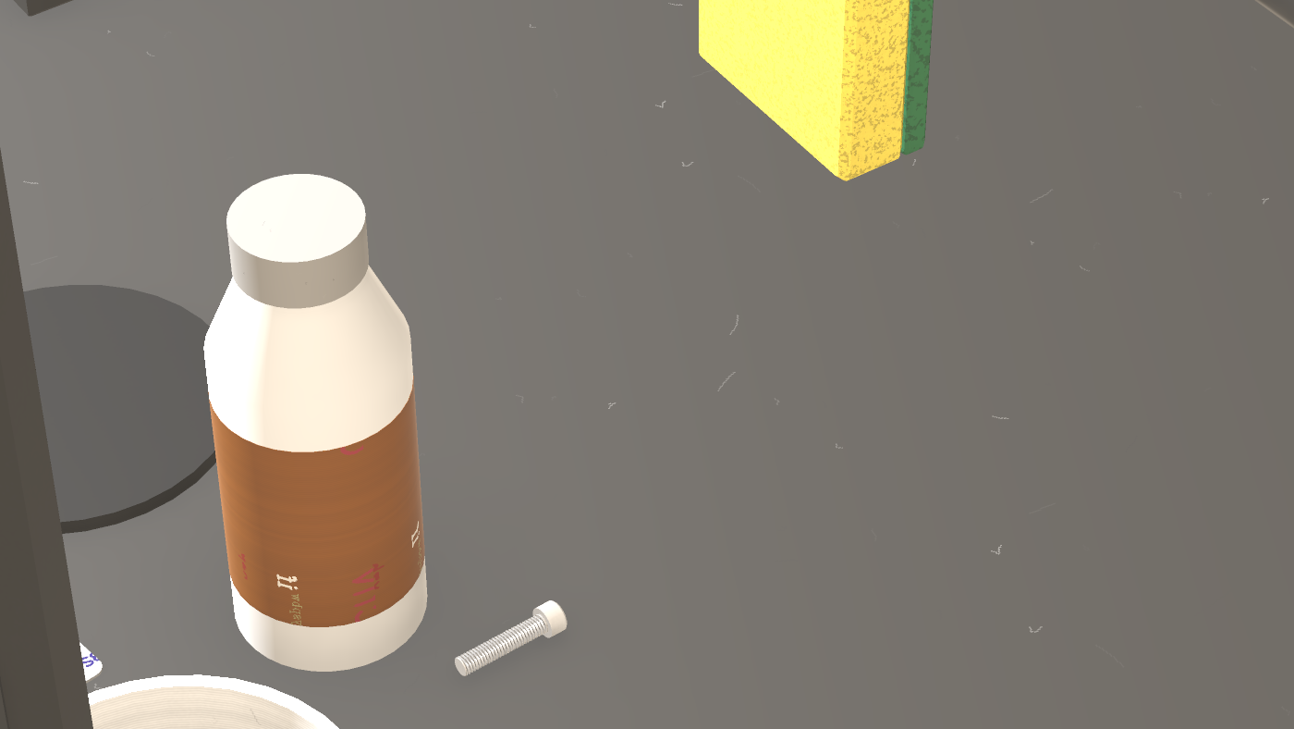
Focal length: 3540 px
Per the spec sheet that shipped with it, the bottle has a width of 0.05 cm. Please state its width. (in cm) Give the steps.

0.05 cm can't be right, so I'll go by the picture.
Depth ≈ 79.1 cm
Opposite edges: (213, 433), (415, 411)
Apparent size = √((415 - 213)² + (433 - 411)²) = 203 px
Real size = depth · apparent size / focal length = 79.1 · 203 / 3540 = 4.5 cm
